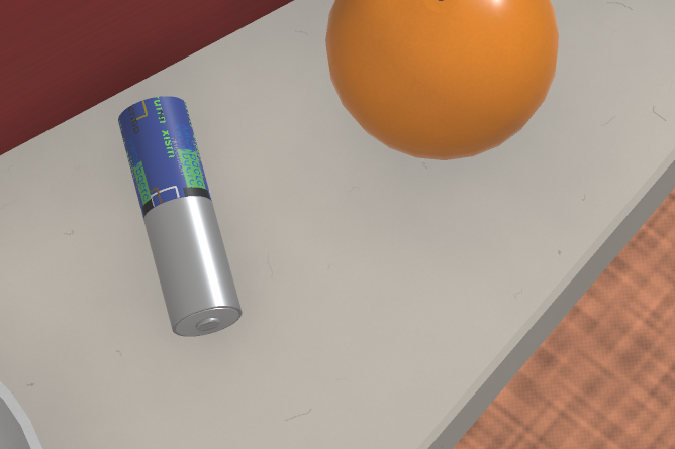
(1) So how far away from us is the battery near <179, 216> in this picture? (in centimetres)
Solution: 97.8 centimetres
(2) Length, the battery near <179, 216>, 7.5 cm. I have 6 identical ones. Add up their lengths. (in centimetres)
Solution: 45 centimetres
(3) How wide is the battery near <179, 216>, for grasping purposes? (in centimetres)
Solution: 2.1 centimetres
